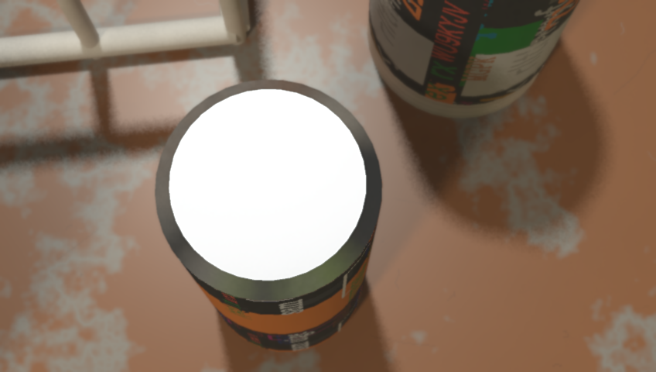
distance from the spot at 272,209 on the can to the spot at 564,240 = 17 cm
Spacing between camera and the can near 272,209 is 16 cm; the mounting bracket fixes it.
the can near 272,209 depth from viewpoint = 16 cm
